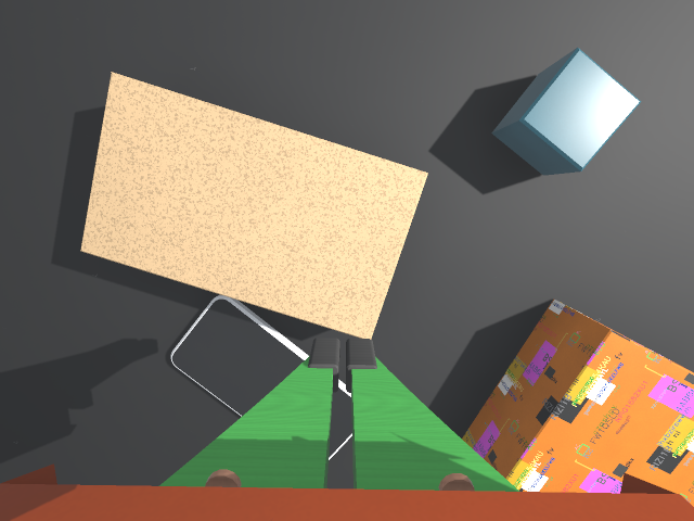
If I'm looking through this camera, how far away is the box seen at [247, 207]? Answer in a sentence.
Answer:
The z-distance from the camera to the box seen at [247, 207] is 20.5cm.
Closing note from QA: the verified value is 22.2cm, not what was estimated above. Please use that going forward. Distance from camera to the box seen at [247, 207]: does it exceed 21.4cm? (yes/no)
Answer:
yes
